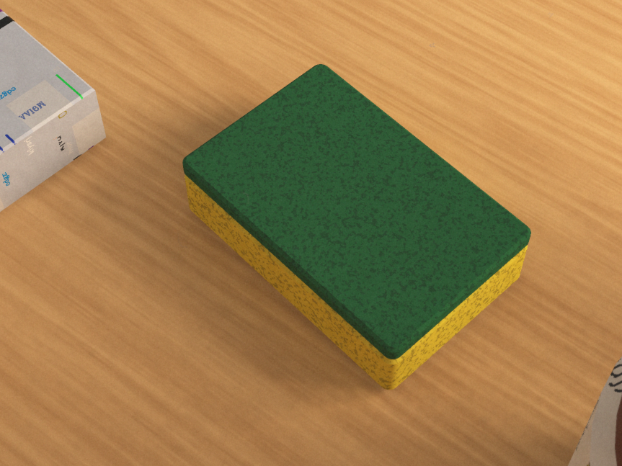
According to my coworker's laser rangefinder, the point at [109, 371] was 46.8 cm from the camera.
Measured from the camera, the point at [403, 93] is 54.7 cm away.
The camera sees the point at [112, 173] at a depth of 52.1 cm.
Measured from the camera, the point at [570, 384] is 46.4 cm away.
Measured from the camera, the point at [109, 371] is 46.8 cm away.
